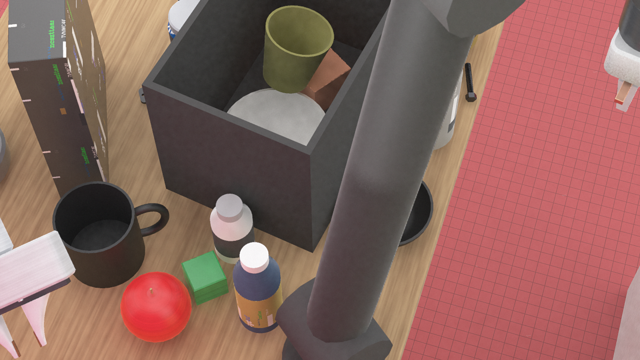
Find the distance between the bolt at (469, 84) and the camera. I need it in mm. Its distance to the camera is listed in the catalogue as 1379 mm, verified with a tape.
1379 mm

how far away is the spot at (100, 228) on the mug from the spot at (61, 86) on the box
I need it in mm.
209 mm

